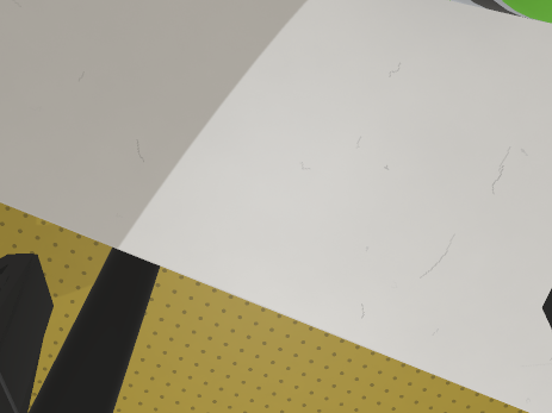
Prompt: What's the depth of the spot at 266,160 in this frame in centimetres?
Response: 30.3

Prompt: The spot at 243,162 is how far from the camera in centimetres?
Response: 30.3

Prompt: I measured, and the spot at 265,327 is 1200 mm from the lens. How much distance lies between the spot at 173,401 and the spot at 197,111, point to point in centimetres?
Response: 108.3

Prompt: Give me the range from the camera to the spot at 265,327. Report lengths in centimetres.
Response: 120

